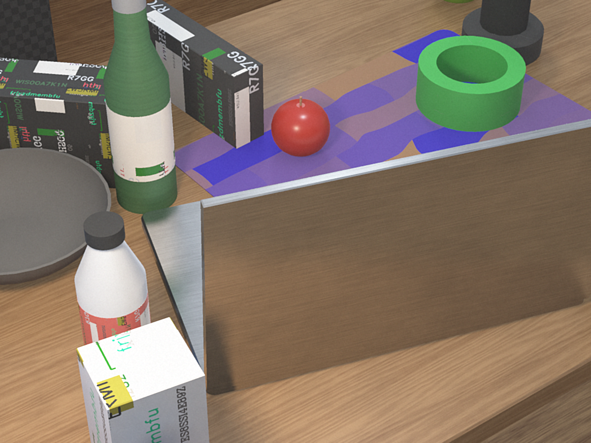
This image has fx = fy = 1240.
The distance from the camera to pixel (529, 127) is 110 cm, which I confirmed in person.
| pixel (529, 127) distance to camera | 110 cm. |
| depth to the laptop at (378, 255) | 80 cm. |
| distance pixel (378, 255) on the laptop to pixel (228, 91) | 29 cm. |
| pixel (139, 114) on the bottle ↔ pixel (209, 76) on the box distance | 13 cm. |
